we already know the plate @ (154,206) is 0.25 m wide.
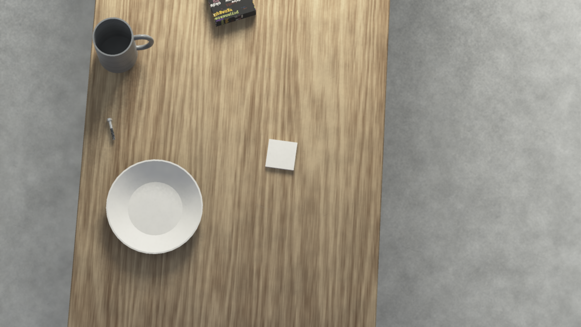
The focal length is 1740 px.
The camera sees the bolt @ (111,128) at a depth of 4.59 m.
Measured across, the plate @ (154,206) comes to 0.25 m.
